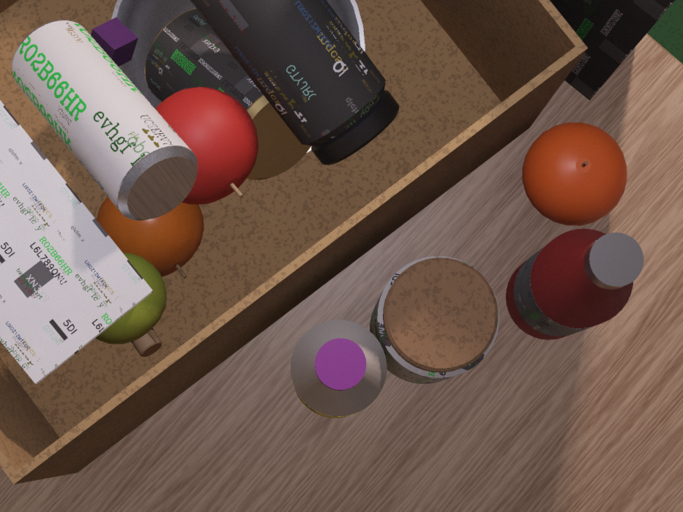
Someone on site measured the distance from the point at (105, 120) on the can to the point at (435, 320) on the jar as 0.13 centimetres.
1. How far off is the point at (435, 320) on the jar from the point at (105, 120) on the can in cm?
About 23 centimetres, going by the photo. Is 0.13 centimetres a typo?
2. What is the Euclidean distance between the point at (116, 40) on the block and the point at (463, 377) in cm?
Just about 33.2 centimetres.
